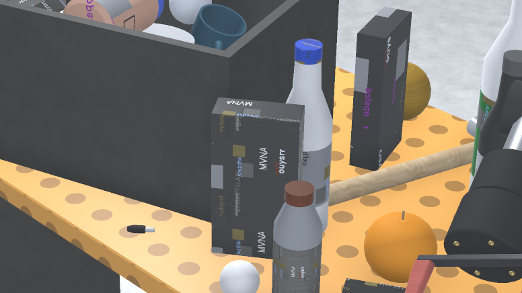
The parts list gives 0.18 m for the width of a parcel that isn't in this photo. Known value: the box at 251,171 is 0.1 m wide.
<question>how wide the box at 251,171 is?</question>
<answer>According to the information above, 0.1 m.</answer>
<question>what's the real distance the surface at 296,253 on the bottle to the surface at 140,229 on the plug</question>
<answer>I get 0.25 m.</answer>
